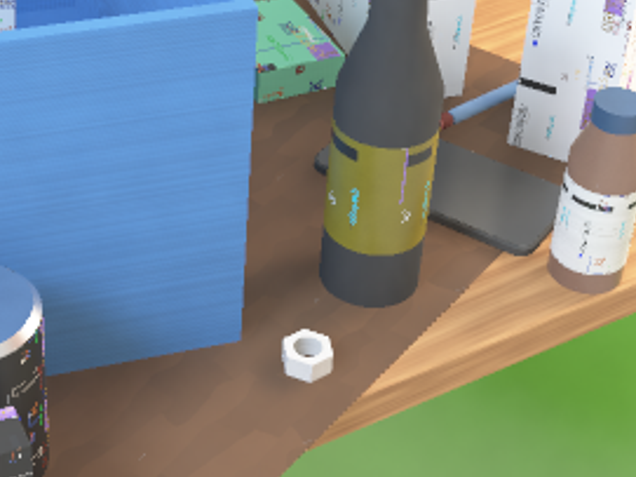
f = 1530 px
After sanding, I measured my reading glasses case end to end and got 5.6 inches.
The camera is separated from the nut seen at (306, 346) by 34.4 inches.
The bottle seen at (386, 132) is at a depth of 32.9 inches.
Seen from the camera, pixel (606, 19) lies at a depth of 38.2 inches.
